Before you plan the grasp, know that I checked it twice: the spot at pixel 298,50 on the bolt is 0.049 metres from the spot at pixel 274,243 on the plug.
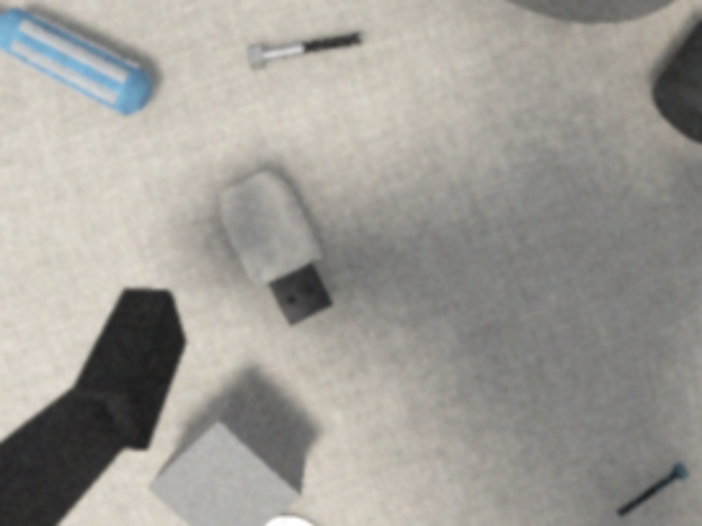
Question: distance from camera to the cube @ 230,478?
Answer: 0.144 metres

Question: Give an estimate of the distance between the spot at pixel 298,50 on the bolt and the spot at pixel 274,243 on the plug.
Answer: 0.049 metres

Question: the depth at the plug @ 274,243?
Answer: 0.157 metres

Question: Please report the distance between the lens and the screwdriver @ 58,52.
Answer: 0.149 metres

